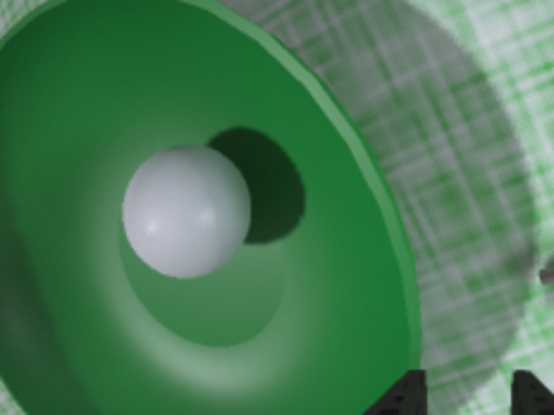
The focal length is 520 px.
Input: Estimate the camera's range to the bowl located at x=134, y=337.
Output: It's roughly 23 centimetres from the lens.
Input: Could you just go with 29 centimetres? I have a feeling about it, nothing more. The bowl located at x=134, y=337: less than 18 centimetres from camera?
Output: no
